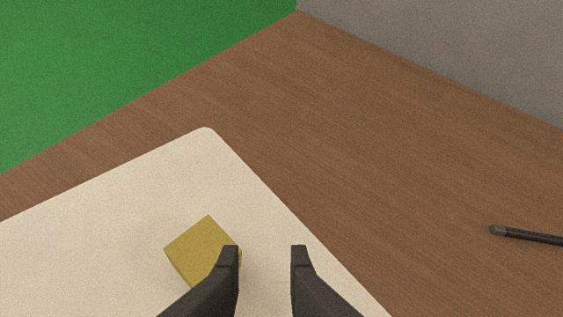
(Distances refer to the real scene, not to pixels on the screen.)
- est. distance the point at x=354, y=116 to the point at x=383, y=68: 16 centimeters
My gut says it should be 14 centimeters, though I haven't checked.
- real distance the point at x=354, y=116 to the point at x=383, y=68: 16 centimeters
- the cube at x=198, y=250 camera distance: 21 centimeters
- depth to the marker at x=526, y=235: 30 centimeters
